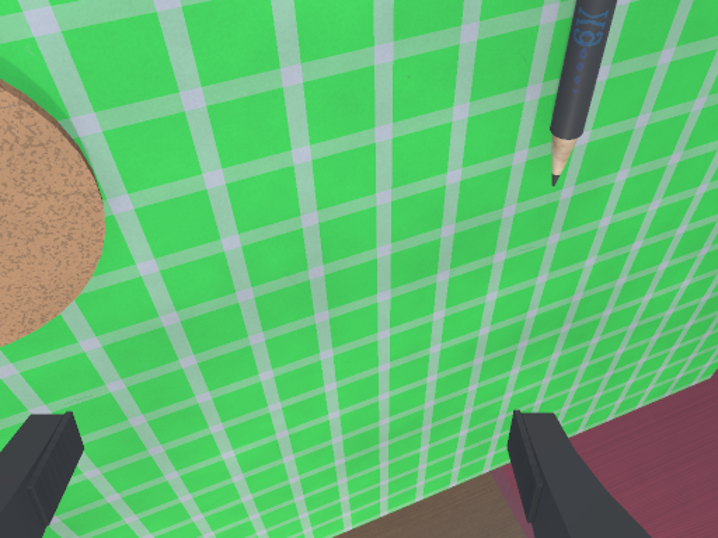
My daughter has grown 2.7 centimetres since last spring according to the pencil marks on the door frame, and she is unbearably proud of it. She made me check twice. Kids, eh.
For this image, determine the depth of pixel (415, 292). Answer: About 26.4 centimetres from the camera.
